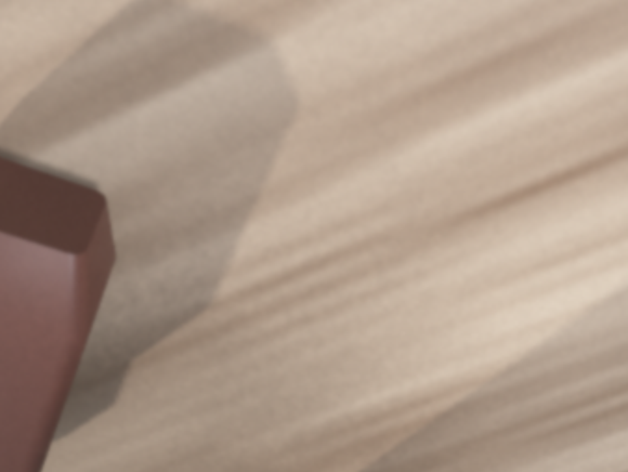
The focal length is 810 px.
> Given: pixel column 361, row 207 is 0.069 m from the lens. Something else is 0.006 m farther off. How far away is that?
0.075 m
